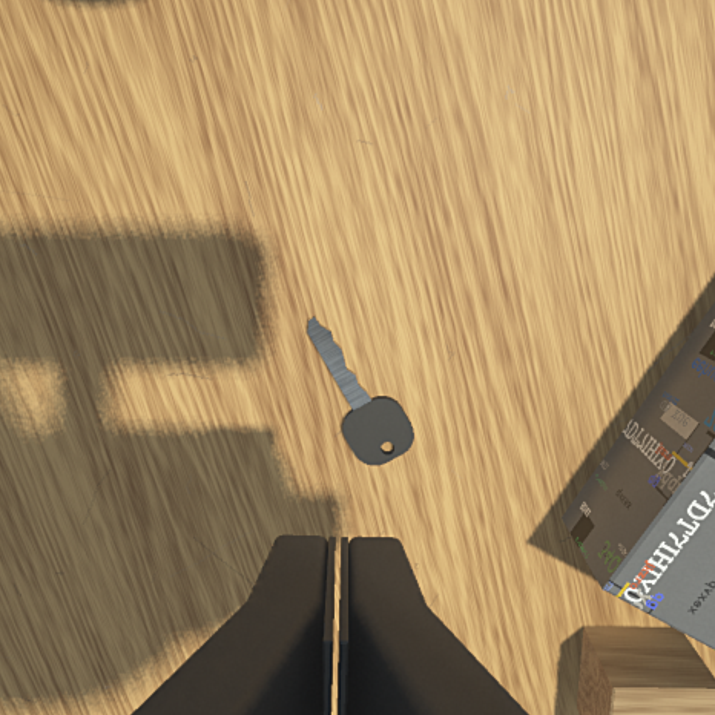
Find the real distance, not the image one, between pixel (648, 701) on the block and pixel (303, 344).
13.9 centimetres

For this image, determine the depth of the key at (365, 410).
21.1 centimetres

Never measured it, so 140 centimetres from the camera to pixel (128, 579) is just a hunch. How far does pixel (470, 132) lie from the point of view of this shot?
19.7 centimetres

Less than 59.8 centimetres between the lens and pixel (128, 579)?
yes

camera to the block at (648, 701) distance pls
20.1 centimetres

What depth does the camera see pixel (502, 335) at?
20.9 centimetres

